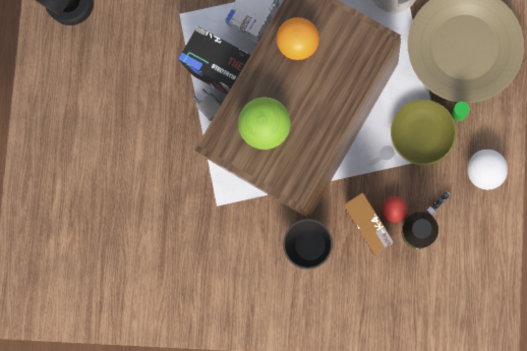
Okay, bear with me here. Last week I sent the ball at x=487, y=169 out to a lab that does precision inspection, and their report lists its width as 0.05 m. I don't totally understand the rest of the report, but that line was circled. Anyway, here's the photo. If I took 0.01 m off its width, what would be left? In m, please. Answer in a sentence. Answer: It works out to 0.04 m.
